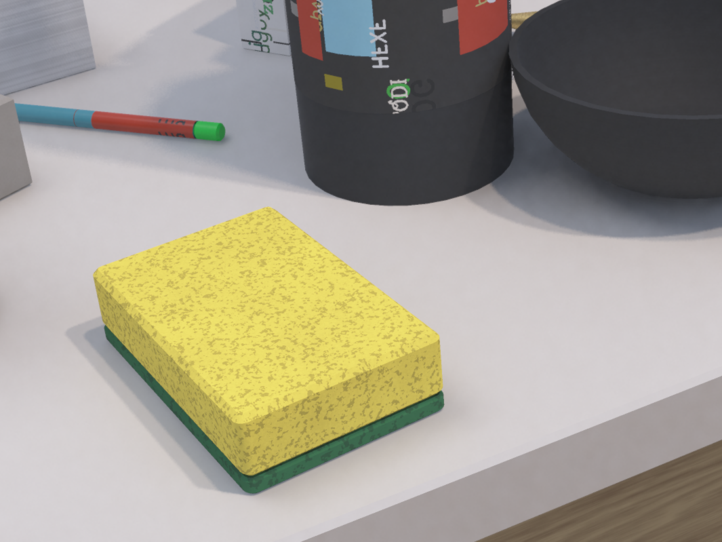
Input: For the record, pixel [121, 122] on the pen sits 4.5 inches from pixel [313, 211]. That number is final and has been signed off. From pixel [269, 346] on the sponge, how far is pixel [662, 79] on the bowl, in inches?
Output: 9.3
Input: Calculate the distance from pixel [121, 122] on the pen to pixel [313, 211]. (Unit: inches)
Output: 4.5
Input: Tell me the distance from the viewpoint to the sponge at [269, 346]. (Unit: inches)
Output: 15.9
